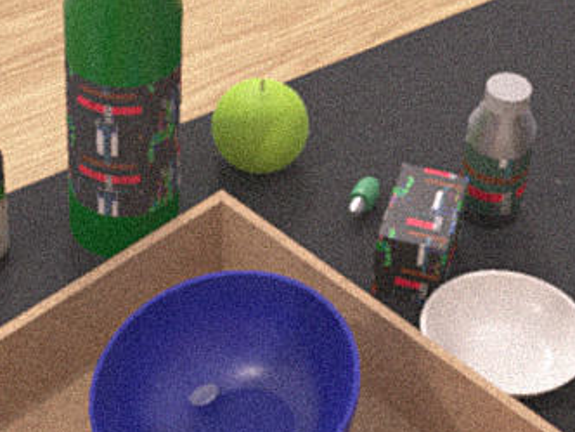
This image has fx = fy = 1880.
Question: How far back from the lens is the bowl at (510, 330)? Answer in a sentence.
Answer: The bowl at (510, 330) is at a depth of 124.9 cm.

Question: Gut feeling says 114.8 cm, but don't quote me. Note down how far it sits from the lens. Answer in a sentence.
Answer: The bowl at (510, 330) has a depth from the camera of 124.9 cm.

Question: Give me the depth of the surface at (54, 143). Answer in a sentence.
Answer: The surface at (54, 143) is at a depth of 244 cm.

